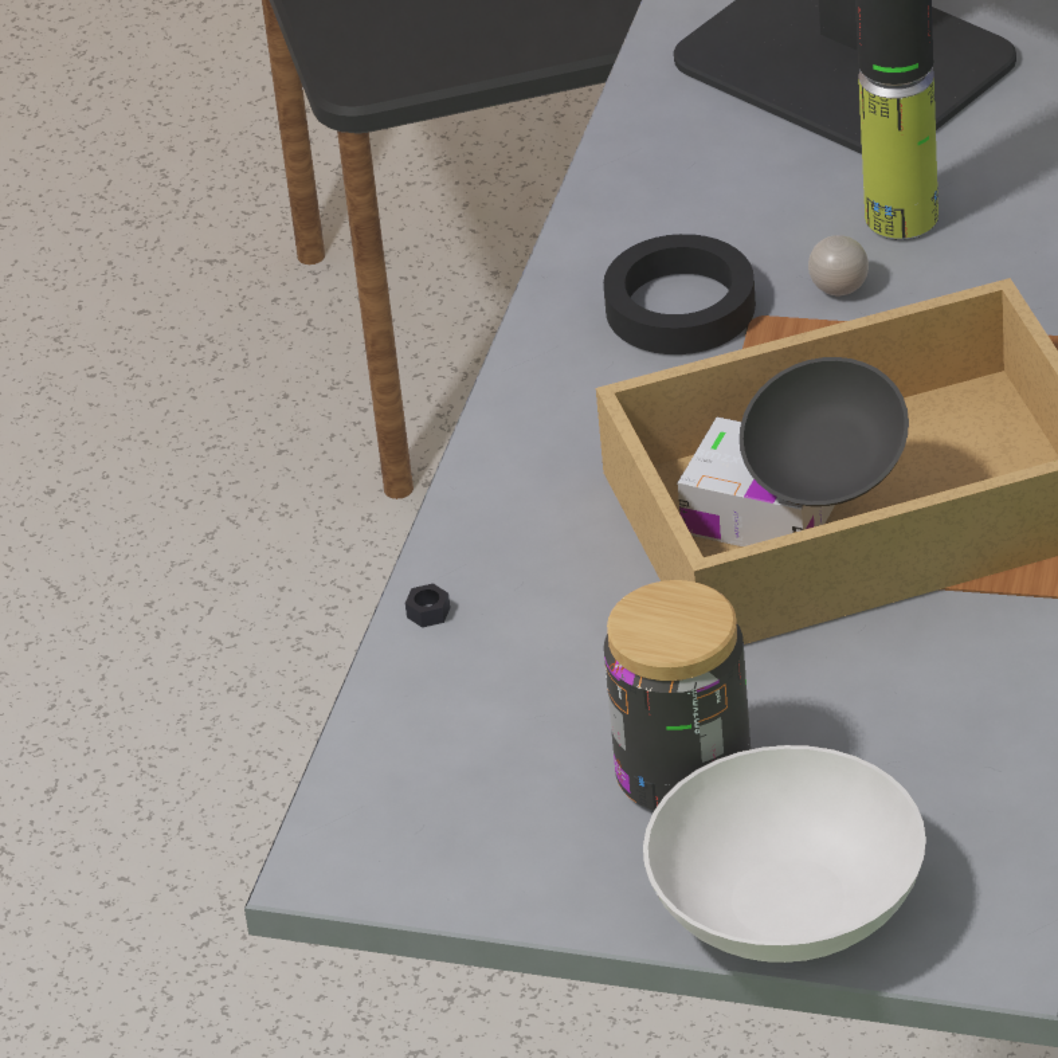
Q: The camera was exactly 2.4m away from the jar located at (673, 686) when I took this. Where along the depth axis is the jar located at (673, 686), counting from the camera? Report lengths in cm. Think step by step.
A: Depth ≈ 240.0 cm (from the question)
No estimate is needed, so the answer is 240.0 cm.
